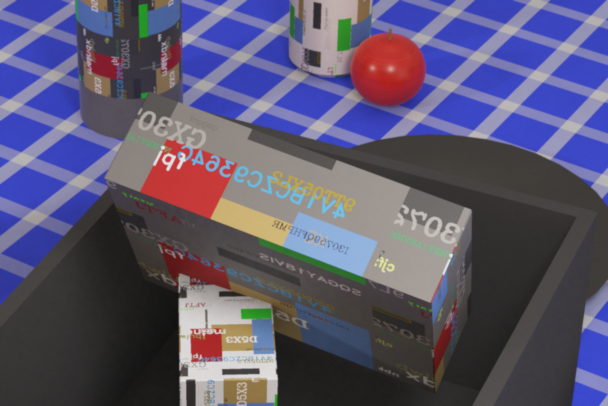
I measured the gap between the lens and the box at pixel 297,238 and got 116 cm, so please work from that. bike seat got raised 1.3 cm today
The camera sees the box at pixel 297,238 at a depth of 116 cm.
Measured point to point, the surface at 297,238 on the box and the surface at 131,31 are 54.5 cm apart.
